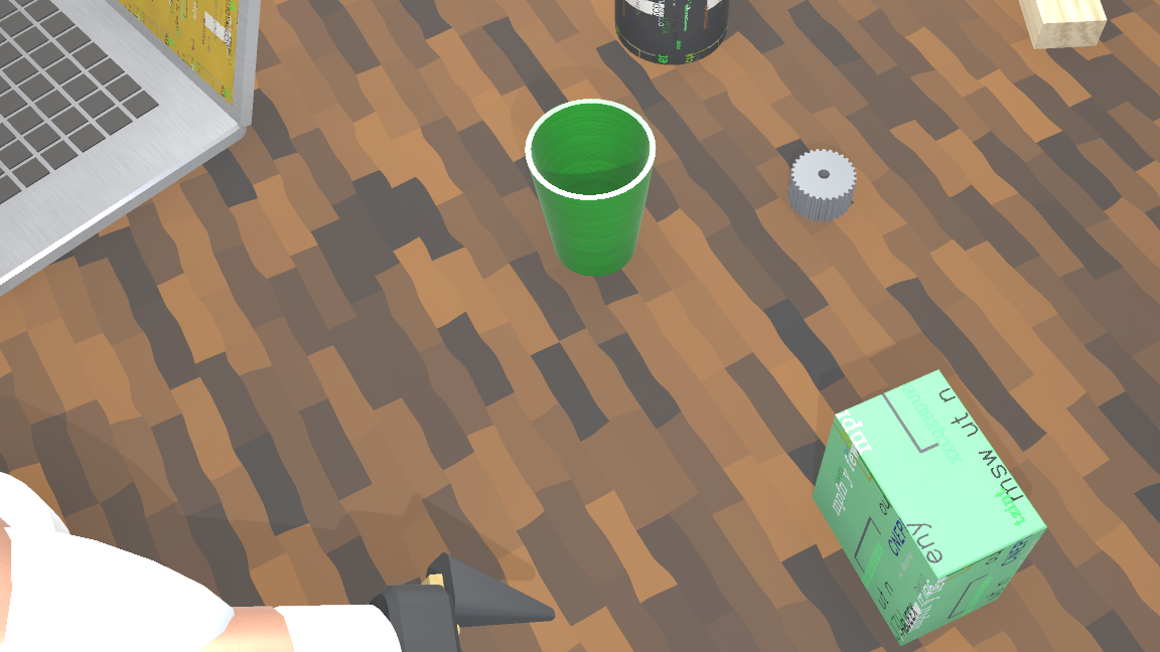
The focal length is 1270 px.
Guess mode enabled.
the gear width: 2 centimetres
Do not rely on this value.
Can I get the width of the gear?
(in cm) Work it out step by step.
Distance ≈ 73.7 cm
Edges: (789, 178), (853, 192)
Span in the image = √((853 − 789)² + (192 − 178)²) = 66 px
True span = distance × span in the image / focal length = 73.7 × 66 / 1270 = 3.8 cm
